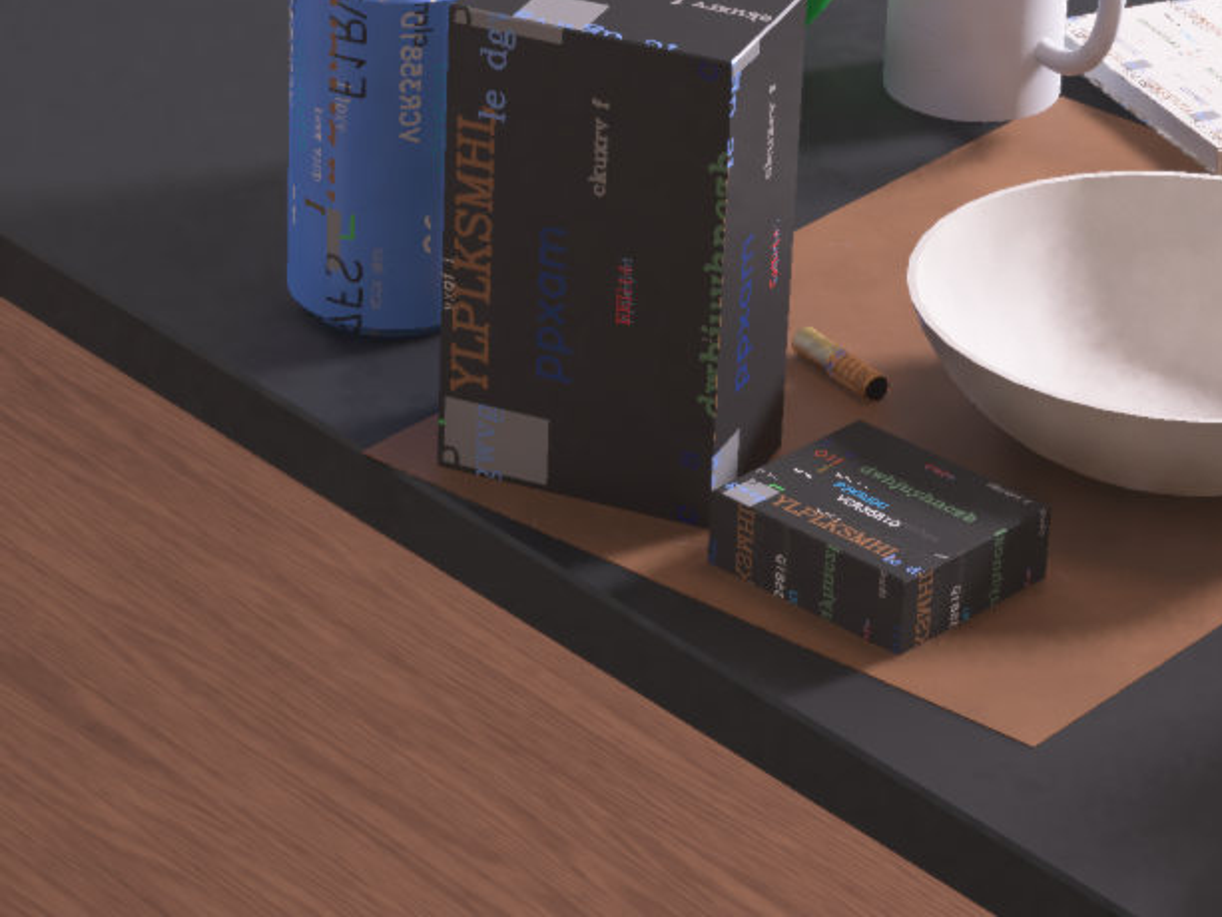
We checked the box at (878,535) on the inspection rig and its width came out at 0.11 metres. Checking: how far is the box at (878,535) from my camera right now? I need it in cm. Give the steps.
Real size = 11.0 cm (as stated)
Endpoints: (744, 474), (1006, 595)
Size in the image = sqrt((1006 - 744)^2 + (595 - 474)^2) = 289 px
Focal length ≈ 5390 px
Distance from the camera = focal length * real size / size in the image = 5390 * 11.0 / 289 = 205.2 cm
